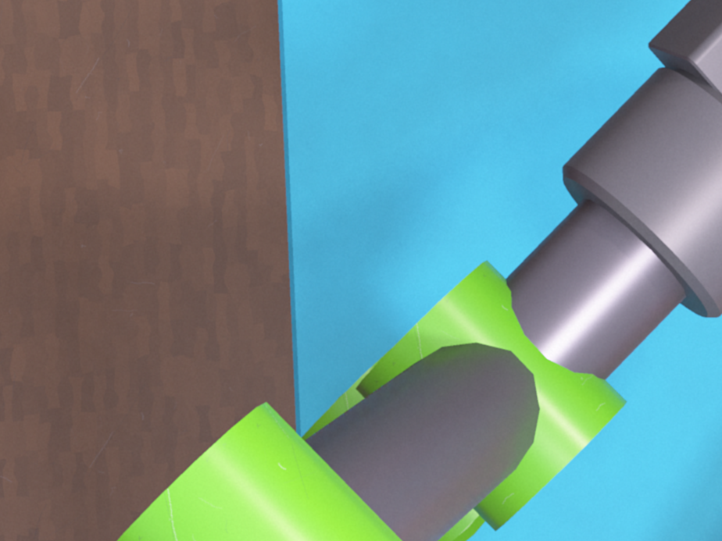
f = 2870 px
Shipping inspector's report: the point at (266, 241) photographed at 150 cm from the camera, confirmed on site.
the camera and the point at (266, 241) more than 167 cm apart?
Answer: no
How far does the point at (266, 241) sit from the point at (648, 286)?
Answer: 81.2 cm
